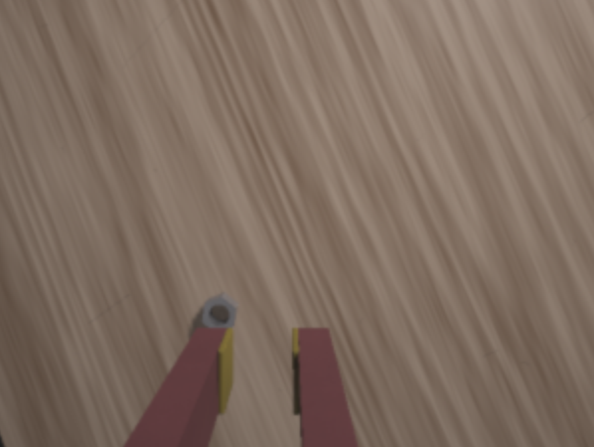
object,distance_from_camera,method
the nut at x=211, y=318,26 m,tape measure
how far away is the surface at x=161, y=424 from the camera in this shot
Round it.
around 9 centimeters
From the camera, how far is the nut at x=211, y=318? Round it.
Roughly 26 centimeters. The 26 m figure must have the wrong number or unit.
